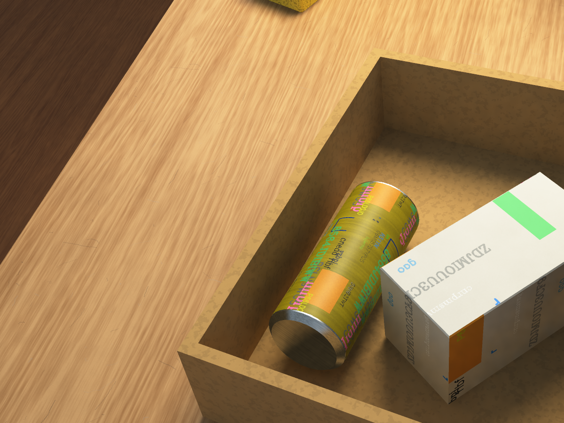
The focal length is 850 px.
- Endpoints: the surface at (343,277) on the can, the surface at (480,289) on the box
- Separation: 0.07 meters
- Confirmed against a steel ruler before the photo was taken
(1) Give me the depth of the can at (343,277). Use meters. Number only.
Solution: 0.435
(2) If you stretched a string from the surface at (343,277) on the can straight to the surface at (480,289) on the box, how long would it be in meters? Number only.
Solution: 0.07
